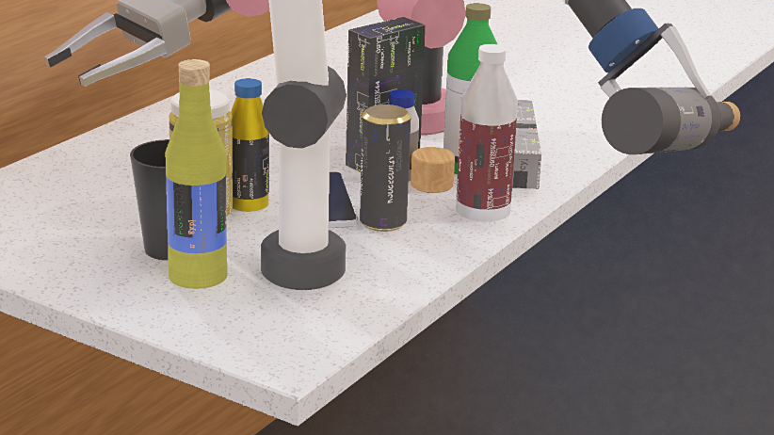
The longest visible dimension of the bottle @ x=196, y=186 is 24 centimeters.
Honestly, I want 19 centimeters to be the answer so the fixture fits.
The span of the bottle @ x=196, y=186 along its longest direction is 24 centimeters.
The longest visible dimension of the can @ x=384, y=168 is 14 centimeters.
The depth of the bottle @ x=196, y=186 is 150 centimeters.
